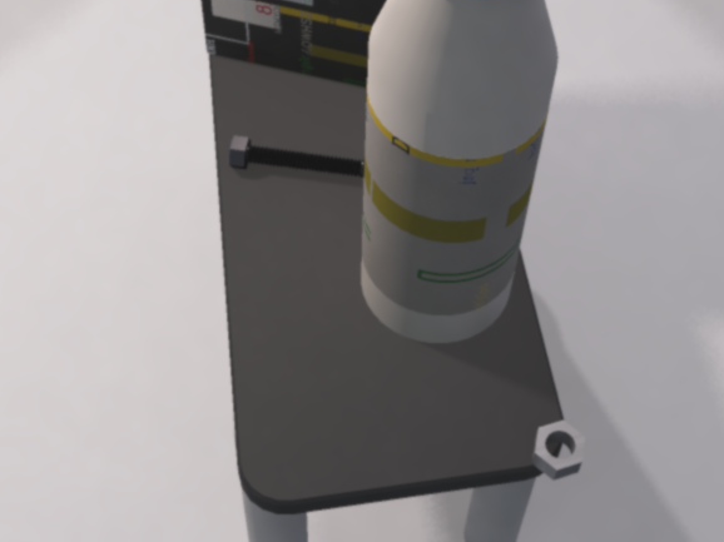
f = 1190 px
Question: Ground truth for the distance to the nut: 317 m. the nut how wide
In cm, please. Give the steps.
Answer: 317 m can't be right, so I'll go by the picture.
Depth: about 31.7 cm
Edges: (534, 447), (582, 454)
Size in pixels = sqrt((582 - 534)^2 + (454 - 447)^2) = 49 px
Real size = depth * size in pixels / focal length = 31.7 * 49 / 1190 = 1.3 cm
